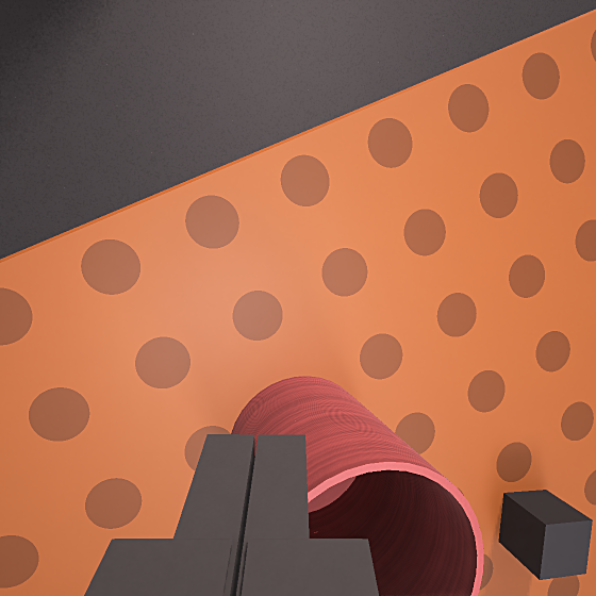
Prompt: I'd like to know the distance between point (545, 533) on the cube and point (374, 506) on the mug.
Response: About 12 cm

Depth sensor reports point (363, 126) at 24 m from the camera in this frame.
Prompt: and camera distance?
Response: I think there's been a mix-up: it looks like 24.5 cm, not 24 m.

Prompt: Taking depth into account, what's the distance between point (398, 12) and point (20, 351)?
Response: About 139.4 cm

